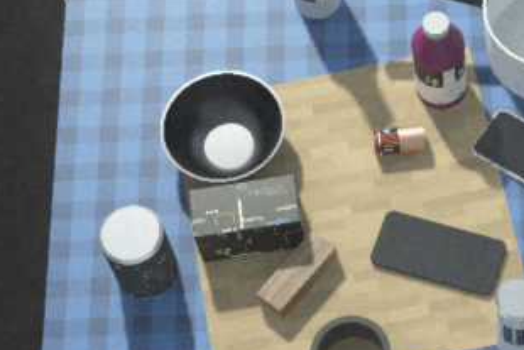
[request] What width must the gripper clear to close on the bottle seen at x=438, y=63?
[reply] 0.06 meters
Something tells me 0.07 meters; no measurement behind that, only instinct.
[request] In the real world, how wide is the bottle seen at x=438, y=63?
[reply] 0.06 meters
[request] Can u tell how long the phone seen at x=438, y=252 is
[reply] 0.15 meters
